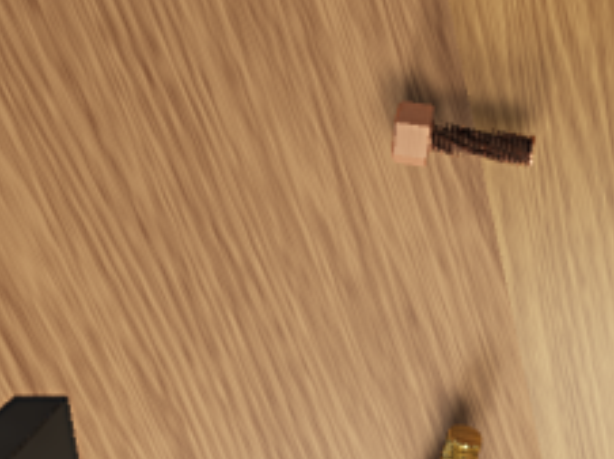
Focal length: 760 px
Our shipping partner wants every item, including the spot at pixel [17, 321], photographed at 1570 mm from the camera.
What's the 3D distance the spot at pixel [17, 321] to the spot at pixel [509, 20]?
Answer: 185 mm.
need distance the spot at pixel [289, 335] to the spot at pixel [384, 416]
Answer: 42 mm.
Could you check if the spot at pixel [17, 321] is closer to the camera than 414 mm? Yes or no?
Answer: Yes.
